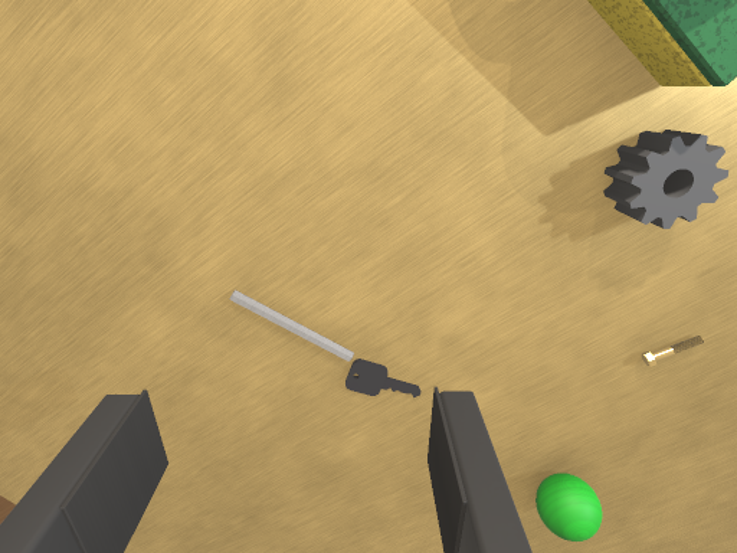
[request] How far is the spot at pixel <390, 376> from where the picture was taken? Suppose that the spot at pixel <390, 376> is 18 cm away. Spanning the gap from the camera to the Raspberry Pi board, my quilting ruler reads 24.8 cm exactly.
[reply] 18 cm
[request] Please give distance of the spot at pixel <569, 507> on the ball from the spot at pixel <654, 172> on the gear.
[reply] 14.8 cm
